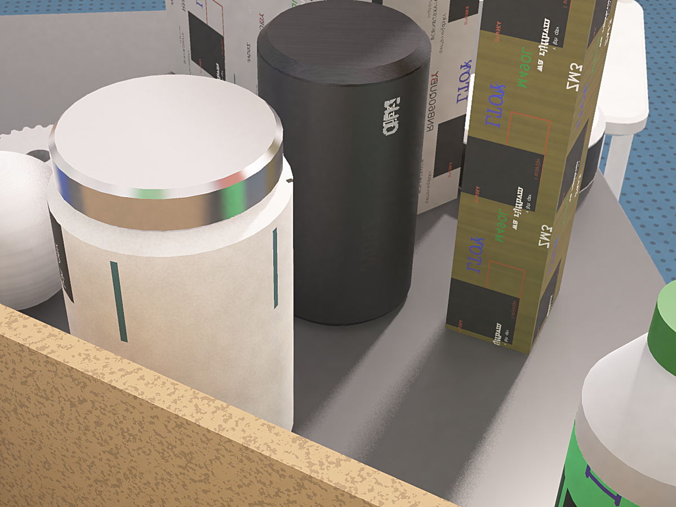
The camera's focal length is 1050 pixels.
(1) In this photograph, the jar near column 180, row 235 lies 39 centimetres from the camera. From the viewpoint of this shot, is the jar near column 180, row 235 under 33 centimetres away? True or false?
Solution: False
